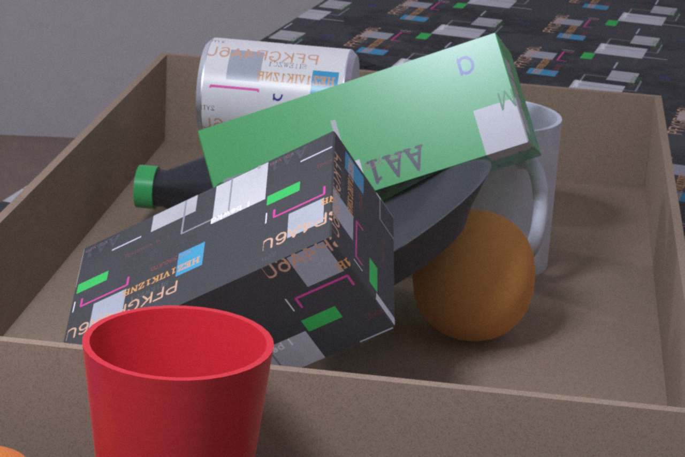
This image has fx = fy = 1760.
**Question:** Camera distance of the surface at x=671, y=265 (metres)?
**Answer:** About 1.064m

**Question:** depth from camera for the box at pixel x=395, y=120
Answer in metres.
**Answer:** About 1.078m

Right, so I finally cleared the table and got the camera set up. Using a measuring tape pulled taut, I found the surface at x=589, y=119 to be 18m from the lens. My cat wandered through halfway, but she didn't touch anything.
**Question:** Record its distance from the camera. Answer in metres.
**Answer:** I think there's been a mix-up: it looks like 1.388m, not 18m.

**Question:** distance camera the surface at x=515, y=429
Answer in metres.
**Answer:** About 0.832m

